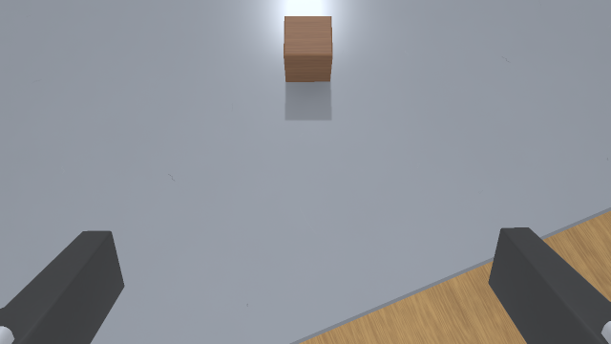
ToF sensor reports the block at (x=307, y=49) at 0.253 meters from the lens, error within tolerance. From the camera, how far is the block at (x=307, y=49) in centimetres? 25.3 centimeters
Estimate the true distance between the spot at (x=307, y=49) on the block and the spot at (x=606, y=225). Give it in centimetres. about 123.4 centimeters
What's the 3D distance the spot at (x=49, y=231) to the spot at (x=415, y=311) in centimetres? about 97.2 centimeters
